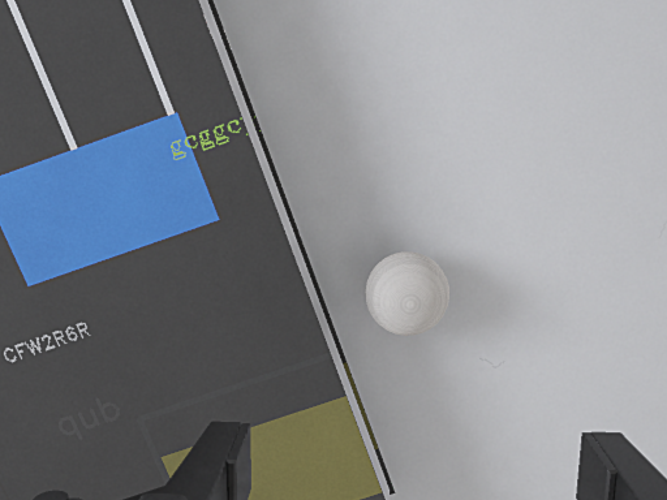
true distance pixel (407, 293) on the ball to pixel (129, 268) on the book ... 3.1 inches
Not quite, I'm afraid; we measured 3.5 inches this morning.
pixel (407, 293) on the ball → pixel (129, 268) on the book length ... 3.5 inches
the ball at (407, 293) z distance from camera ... 9.4 inches
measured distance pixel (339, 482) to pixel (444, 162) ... 4.6 inches
